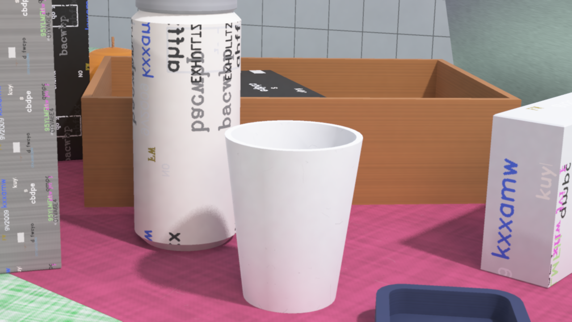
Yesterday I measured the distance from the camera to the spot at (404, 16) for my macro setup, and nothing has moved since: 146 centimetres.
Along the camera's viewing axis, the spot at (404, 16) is 146 centimetres out.
